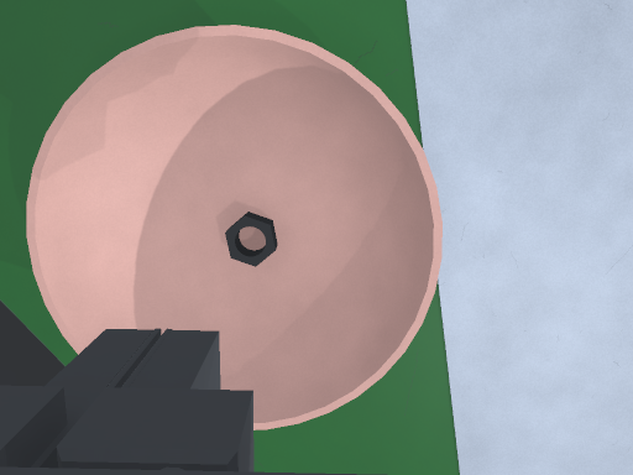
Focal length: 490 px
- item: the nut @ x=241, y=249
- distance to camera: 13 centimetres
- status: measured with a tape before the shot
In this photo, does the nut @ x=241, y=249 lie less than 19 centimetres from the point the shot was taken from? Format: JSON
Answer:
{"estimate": true}
